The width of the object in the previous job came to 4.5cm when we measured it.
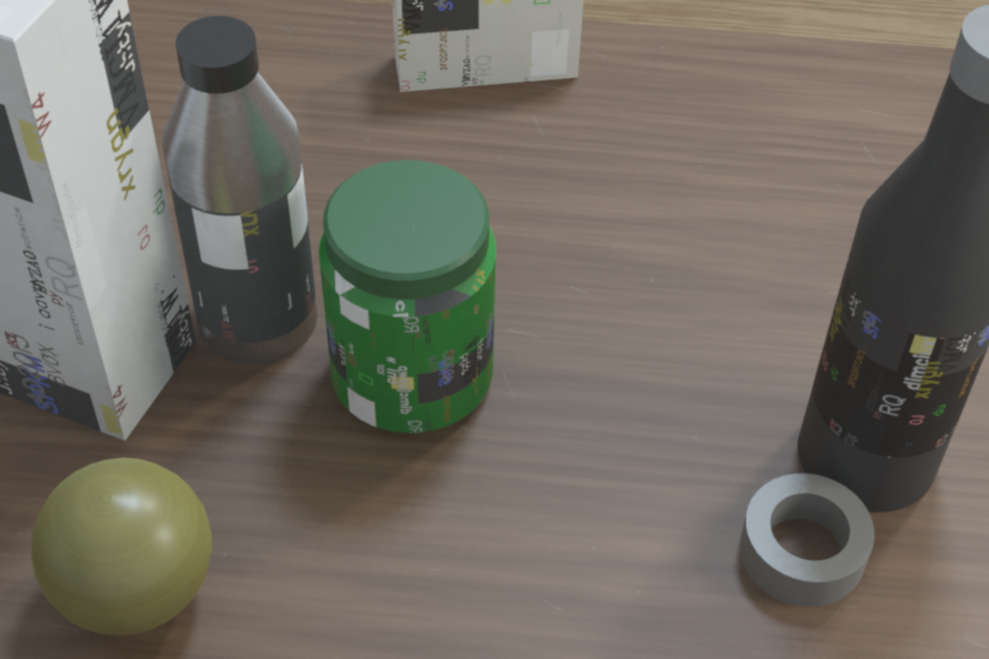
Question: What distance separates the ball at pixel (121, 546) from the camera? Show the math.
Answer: Real size ≈ 6.5 cm
Edge pixels: (32, 546), (211, 546)
Size in the image = 211 − 32 = 179 px
Focal length ≈ 1590 px
Distance = focal length × real size / size in the image = 1590 × 6.5 / 179 = 57.7 cm
